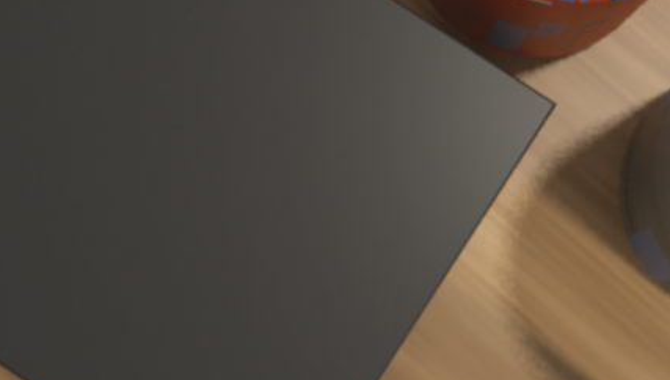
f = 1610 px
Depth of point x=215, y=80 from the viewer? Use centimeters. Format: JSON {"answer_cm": 39.5}
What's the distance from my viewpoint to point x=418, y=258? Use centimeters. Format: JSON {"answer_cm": 39.2}
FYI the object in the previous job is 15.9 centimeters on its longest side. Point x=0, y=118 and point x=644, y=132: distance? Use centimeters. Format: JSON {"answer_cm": 17.3}
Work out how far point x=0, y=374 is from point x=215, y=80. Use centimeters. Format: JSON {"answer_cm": 11.6}
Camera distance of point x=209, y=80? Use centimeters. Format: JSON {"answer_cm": 39.5}
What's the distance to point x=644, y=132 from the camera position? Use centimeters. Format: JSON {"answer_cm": 44}
